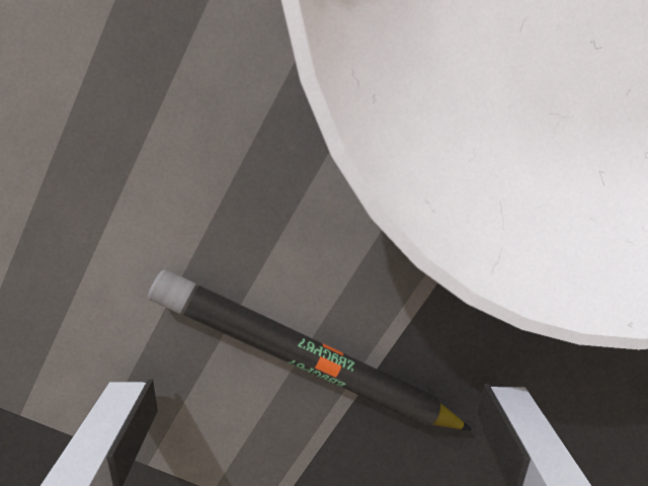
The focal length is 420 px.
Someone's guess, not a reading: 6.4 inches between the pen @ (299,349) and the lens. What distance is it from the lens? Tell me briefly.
Roughly 5.1 inches.
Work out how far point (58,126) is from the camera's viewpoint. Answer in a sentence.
Point (58,126) sits about 4.6 inches away.
